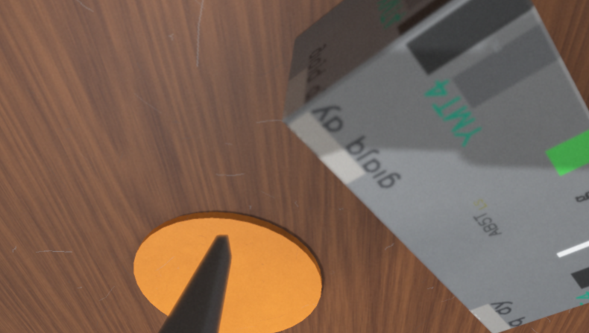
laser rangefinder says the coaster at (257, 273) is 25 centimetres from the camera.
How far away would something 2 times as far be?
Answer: That comes to 50 centimetres.
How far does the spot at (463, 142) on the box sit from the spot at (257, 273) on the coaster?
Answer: 16.2 centimetres
